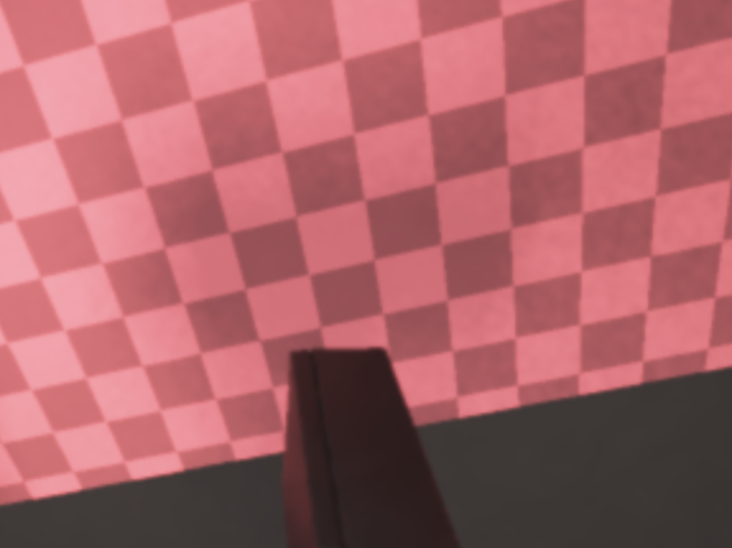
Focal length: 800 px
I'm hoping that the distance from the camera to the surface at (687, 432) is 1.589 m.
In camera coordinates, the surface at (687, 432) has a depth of 1.519 m.
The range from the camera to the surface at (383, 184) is 0.159 m.
